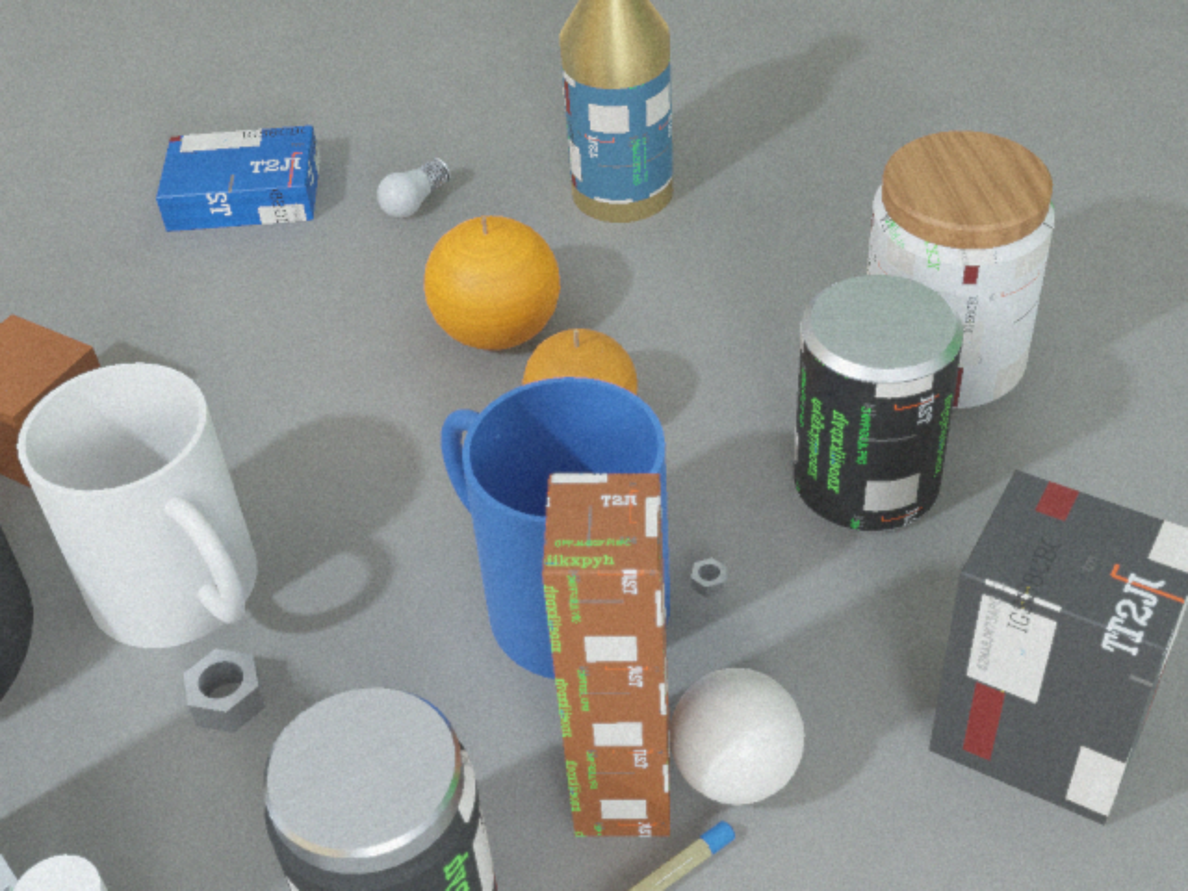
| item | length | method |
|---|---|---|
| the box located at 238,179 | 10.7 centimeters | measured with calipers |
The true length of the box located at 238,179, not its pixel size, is 10.7 centimeters.
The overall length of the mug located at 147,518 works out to 15 centimeters.
